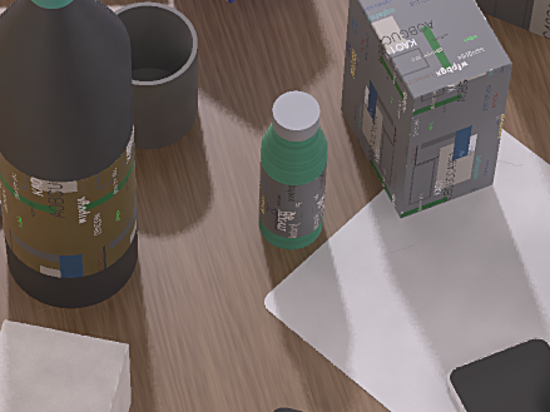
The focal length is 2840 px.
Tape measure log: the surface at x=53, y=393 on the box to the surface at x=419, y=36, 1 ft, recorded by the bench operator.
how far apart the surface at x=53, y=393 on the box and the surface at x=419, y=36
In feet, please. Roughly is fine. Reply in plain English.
You said it's 1 ft.

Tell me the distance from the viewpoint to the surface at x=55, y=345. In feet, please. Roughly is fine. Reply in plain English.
That's 5 ft.

